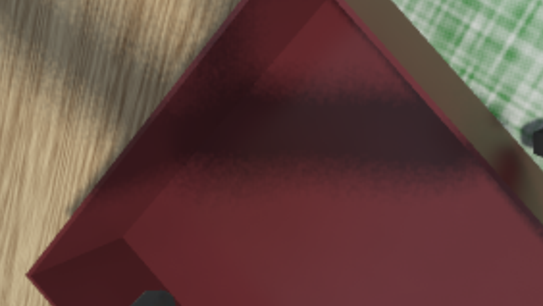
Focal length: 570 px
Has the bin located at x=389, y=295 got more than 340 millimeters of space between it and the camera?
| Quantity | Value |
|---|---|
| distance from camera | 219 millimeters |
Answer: No
